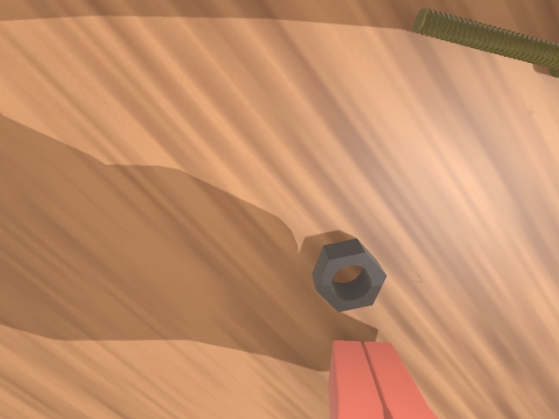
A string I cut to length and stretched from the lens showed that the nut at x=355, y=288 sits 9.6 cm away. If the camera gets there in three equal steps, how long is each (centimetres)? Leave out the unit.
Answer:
3.2
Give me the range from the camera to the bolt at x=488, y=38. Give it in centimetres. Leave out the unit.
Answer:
7.4
